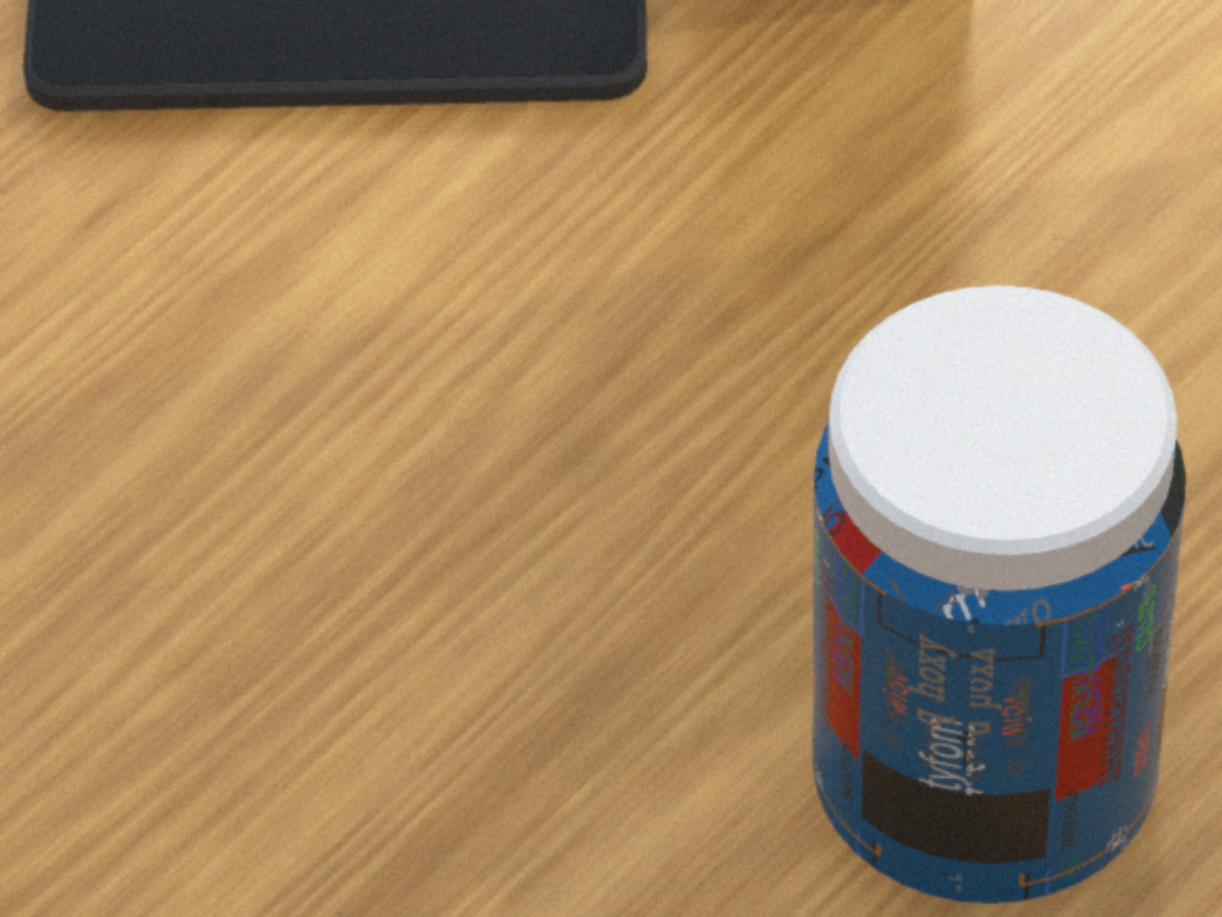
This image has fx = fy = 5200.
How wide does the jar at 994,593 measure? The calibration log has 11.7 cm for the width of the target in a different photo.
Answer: 7.1 cm
